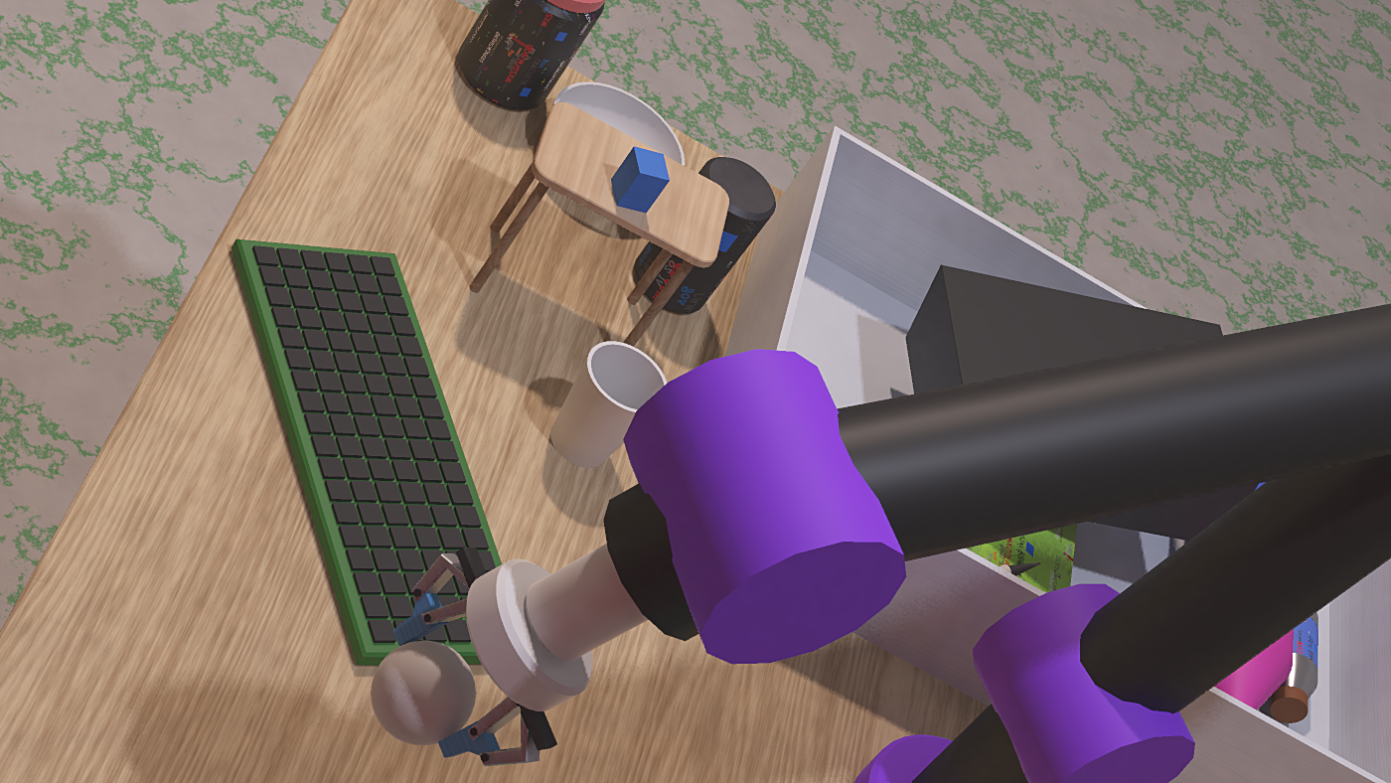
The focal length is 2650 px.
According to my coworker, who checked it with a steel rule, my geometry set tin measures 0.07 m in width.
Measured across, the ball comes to 0.06 m.
